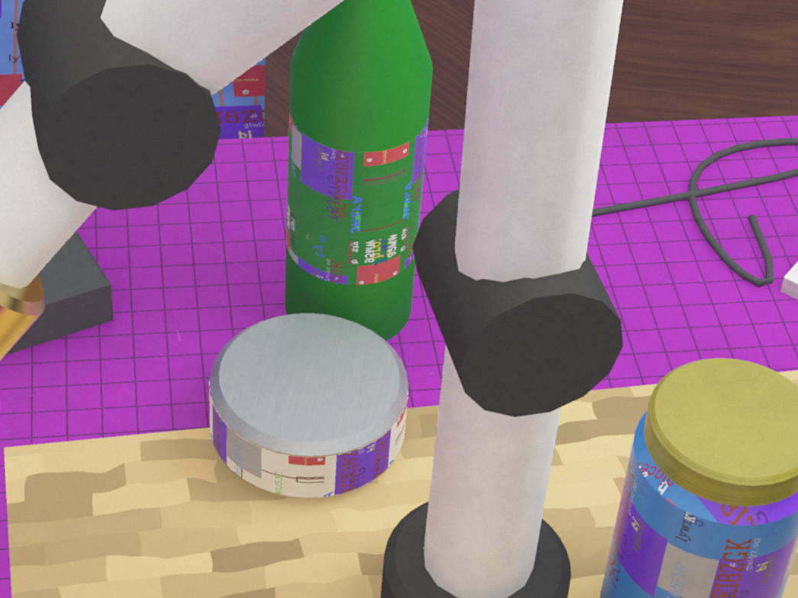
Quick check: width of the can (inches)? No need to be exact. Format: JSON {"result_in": 3}
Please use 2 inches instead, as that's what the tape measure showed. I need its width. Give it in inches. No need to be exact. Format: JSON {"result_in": 2}
